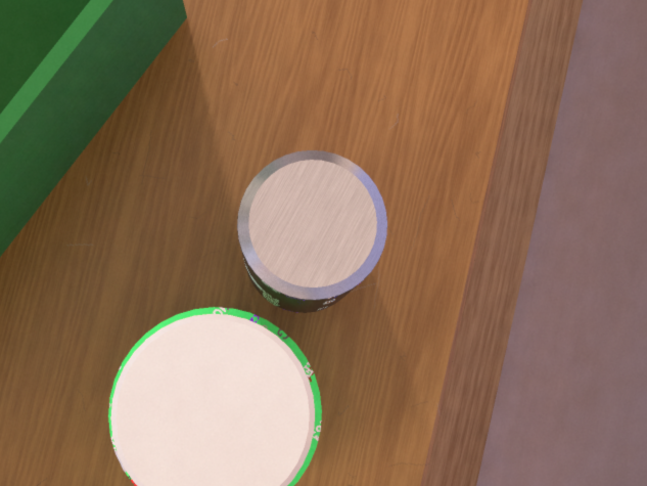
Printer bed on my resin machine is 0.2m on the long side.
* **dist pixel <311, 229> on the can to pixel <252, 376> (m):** 0.05
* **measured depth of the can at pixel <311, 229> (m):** 0.46
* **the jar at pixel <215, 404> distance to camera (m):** 0.45
